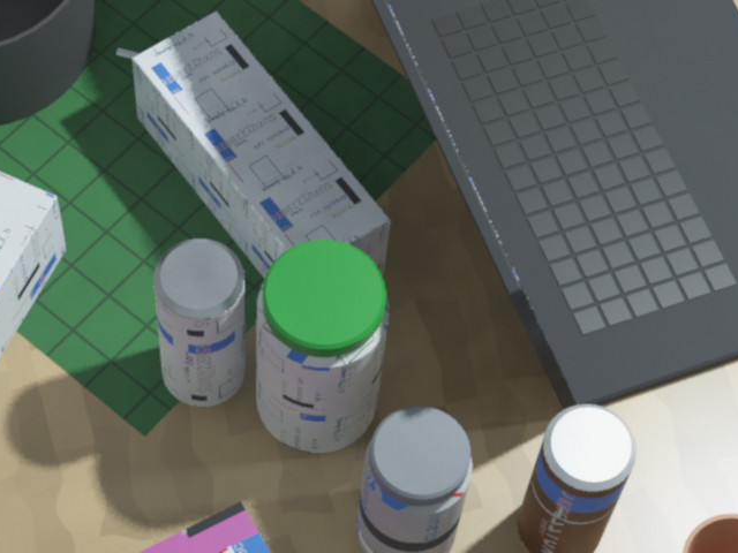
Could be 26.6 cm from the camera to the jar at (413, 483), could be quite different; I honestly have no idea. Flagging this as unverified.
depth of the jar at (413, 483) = 111.2 cm.
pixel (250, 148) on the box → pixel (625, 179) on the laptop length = 26.1 cm.
